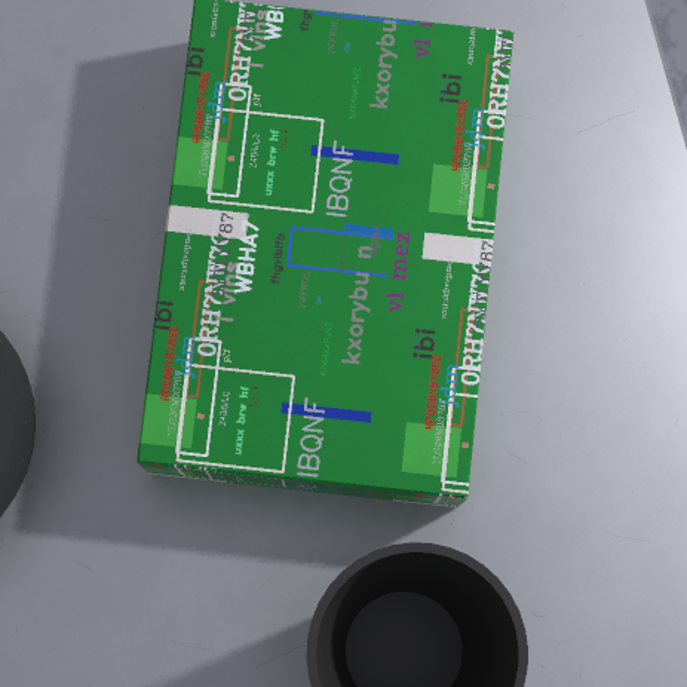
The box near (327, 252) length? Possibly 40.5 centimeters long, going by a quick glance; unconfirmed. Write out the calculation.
Depth ≈ 67.1 cm
Edges: (301, 489), (351, 14)
Size in the image = √((351 − 301)² + (489 − 14)²) = 478 px
Focal length ≈ 1900 px
True size = depth × size in the image ÷ focal length = 67.1 × 478 ÷ 1900 = 16.9 cm
